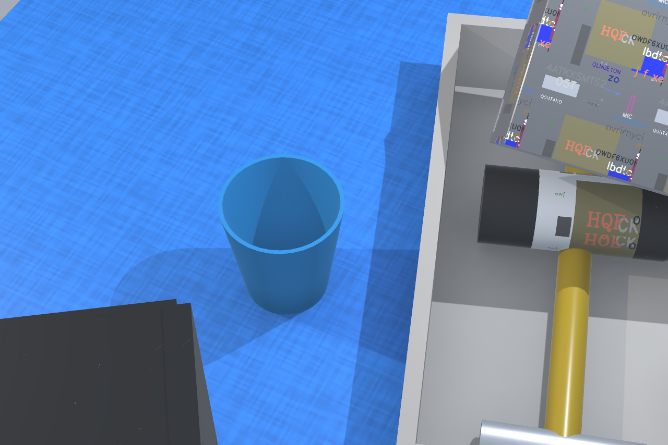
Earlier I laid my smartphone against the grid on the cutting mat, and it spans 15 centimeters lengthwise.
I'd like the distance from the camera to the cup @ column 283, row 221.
It's 92.5 centimeters away.
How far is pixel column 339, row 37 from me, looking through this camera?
I'd say 108.8 centimeters.
